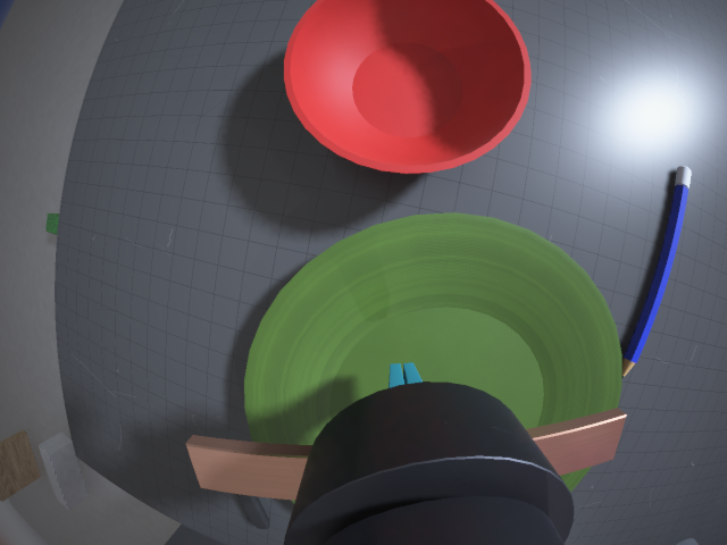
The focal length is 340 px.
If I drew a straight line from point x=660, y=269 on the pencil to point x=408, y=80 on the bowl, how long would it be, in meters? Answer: The vector from point x=660, y=269 on the pencil to point x=408, y=80 on the bowl has a length of 0.174 metres.
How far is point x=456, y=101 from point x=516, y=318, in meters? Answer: Measured in 3D, the distance from point x=456, y=101 to point x=516, y=318 is 0.111 metres.
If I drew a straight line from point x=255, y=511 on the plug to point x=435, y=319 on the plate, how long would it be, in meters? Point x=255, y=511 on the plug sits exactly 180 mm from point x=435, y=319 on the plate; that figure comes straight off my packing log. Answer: The 3D distance between point x=255, y=511 on the plug and point x=435, y=319 on the plate comes to 0.18 metres.
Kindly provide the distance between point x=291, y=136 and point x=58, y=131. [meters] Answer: The Euclidean distance from point x=291, y=136 to point x=58, y=131 measures 2.129 metres.
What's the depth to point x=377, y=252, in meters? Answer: The camera is separated from point x=377, y=252 by 0.149 metres.
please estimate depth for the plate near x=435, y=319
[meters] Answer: Measured from the camera, the plate near x=435, y=319 is 0.159 metres away.
